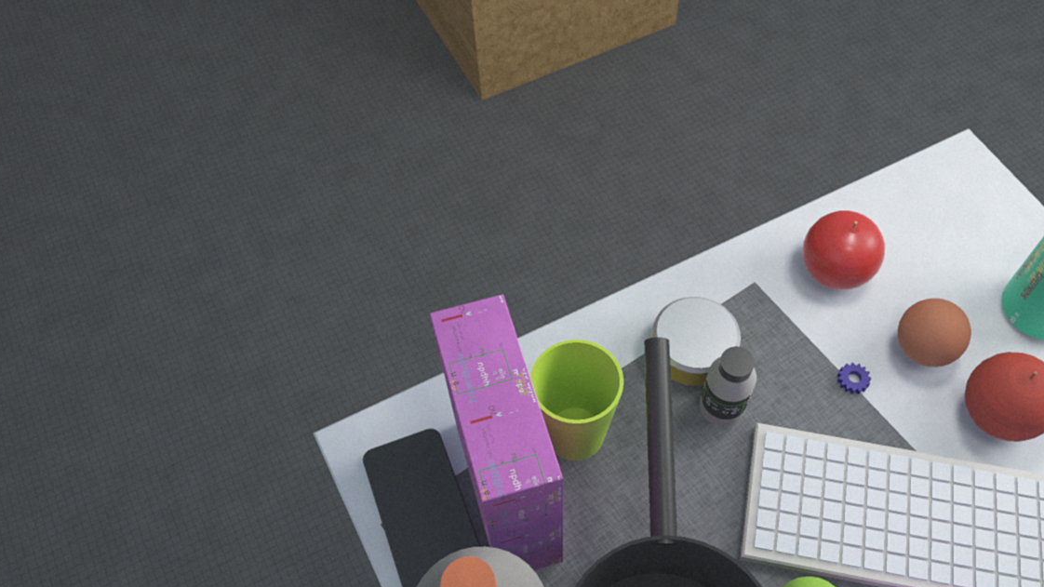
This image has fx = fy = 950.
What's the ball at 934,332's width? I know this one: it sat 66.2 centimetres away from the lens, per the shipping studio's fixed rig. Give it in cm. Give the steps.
Depth: about 66.2 cm, as given
Opposite edges: (909, 357), (960, 307)
Span in the image = sqrt((960 - 909)^2 + (357 - 307)^2) = 71 px
Real span = depth * span in the image / focal length = 66.2 * 71 / 950 = 4.9 cm
